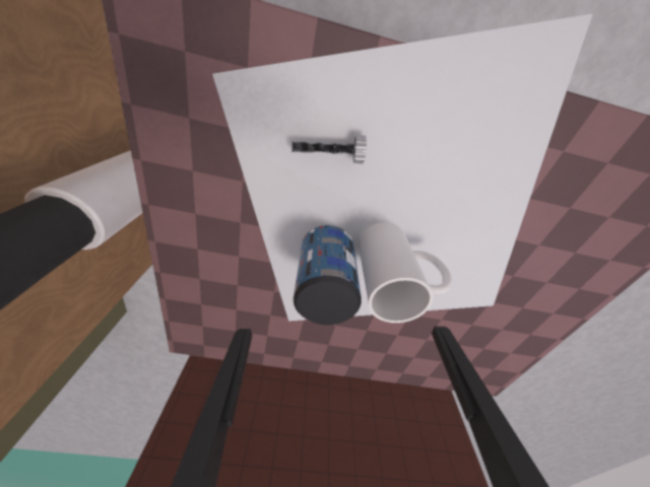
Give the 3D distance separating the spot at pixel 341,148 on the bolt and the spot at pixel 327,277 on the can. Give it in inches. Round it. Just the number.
5
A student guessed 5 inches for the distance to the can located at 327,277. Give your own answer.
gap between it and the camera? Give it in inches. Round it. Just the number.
10
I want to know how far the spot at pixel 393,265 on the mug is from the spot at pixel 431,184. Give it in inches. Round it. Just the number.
5
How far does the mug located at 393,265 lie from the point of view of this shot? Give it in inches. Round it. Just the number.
10
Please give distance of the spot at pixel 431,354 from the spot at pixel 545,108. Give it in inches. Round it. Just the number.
17
